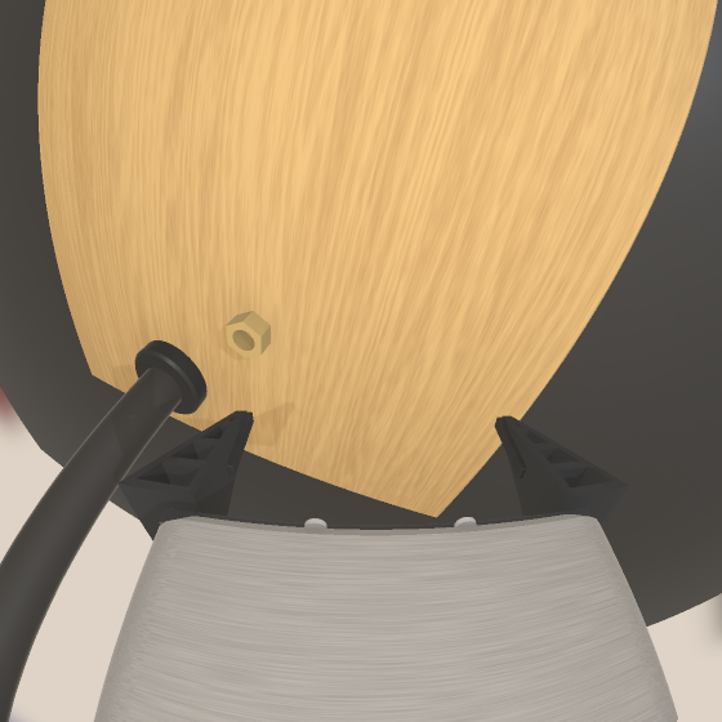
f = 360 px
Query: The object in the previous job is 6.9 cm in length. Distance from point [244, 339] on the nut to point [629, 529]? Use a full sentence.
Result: The distance from point [244, 339] on the nut to point [629, 529] is 209.3 cm.
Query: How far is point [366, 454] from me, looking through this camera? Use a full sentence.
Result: The camera depth at point [366, 454] is 35.1 cm.
